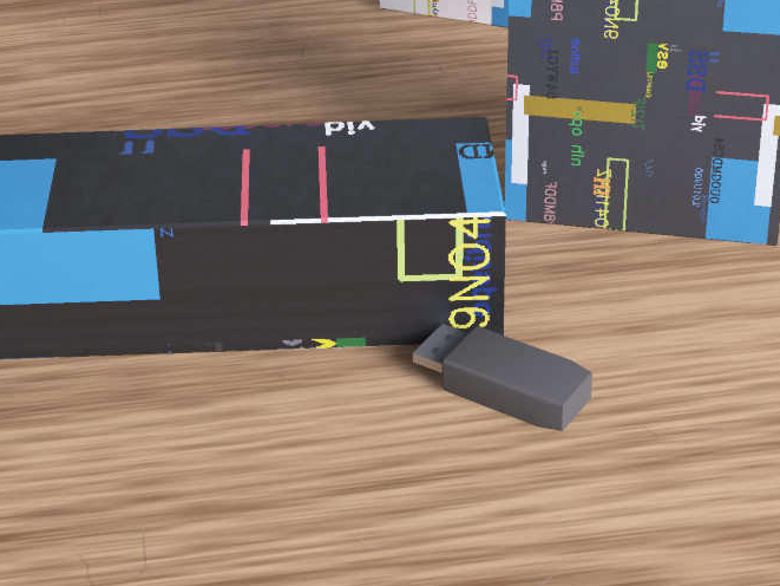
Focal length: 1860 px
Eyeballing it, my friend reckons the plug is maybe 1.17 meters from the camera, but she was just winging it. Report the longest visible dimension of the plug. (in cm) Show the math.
Depth ~ 44.4 cm
Edge pixels: (421, 344), (584, 404)
Apparent size = sqrt((584 - 421)**2 + (404 - 344)**2) = 174 px
Real size = depth * apparent size / focal length = 44.4 * 174 / 1860 = 4.2 cm
